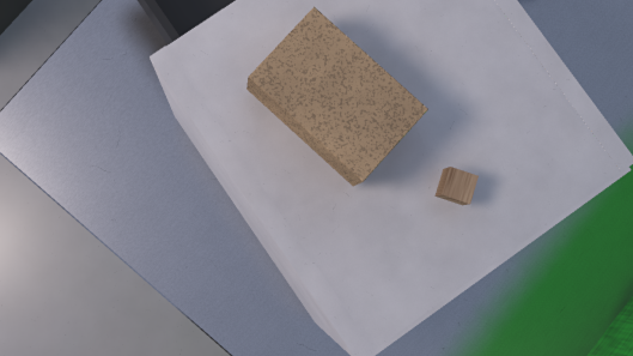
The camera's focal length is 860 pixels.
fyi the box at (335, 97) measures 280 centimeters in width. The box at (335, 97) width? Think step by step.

280 centimeters can't be right, so I'll go by the picture.
Depth ~ 70.4 cm
Edges: (299, 136), (369, 58)
Apparent span = sqrt((369 - 299)**2 + (136 - 58)**2) = 105 px
True span = depth * apparent span / focal length = 70.4 * 105 / 860 = 8.6 cm
